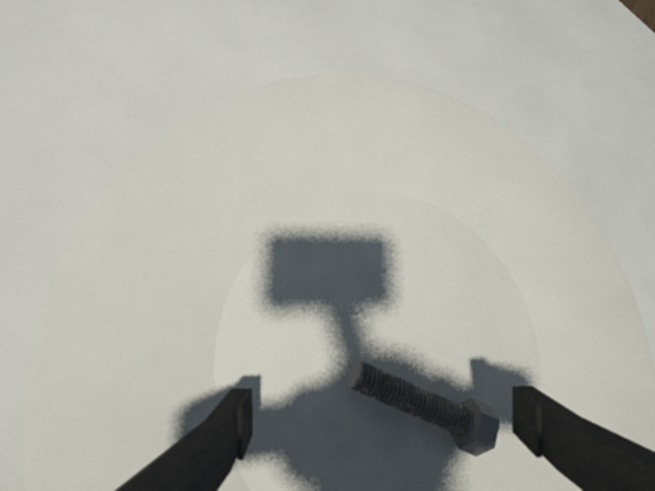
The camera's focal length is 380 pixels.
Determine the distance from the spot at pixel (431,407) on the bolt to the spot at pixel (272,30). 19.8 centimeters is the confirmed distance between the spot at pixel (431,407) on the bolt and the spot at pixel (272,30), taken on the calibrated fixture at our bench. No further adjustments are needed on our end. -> 19.8 centimeters.
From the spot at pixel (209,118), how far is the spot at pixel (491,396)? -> 17.7 centimeters.
